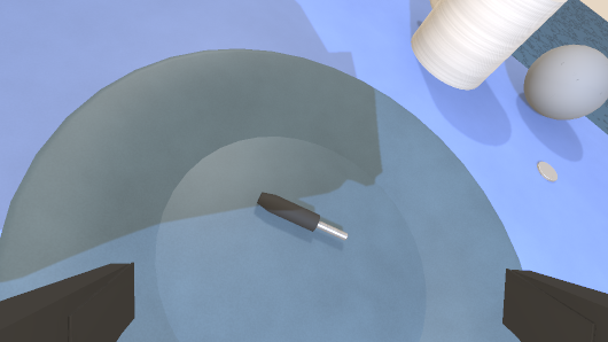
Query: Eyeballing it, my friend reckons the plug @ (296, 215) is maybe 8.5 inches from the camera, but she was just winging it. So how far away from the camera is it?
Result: 7.6 inches.
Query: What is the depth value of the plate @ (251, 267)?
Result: 7.1 inches.
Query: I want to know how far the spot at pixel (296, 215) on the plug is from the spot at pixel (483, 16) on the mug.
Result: 8.7 inches.
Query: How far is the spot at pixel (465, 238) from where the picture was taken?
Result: 9 inches.
